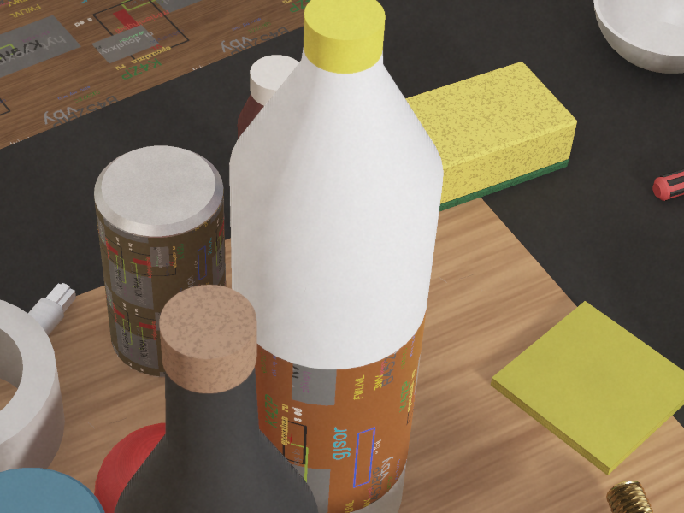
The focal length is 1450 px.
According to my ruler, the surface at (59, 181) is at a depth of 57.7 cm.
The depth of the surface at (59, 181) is 57.7 cm.
